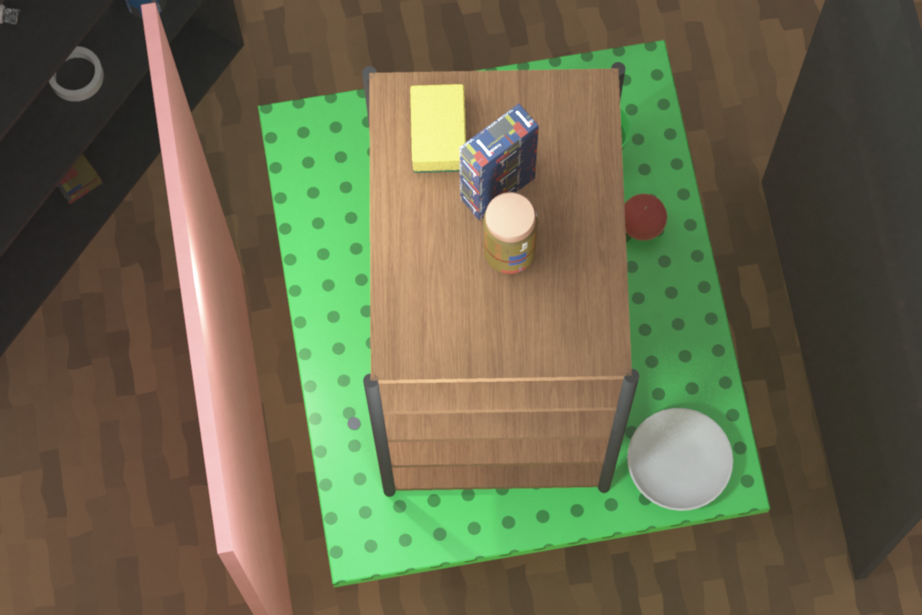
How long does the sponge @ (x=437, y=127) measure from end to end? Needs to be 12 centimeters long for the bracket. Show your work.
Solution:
Depth ≈ 262.3 cm
Edges: (437, 85), (439, 171)
Apparent size = √((439 − 437)² + (171 − 85)²) = 86 px
Focal length ≈ 2100 px
Actual size = depth × apparent size ÷ focal length = 262.3 × 86 ÷ 2100 = 10.7 cm
